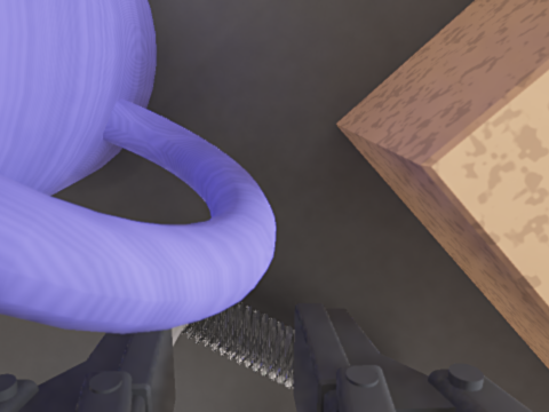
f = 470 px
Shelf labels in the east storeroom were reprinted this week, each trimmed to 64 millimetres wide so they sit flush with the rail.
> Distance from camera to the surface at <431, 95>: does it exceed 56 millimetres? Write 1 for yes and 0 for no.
1
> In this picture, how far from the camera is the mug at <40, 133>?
63 millimetres
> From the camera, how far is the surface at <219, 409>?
150 millimetres
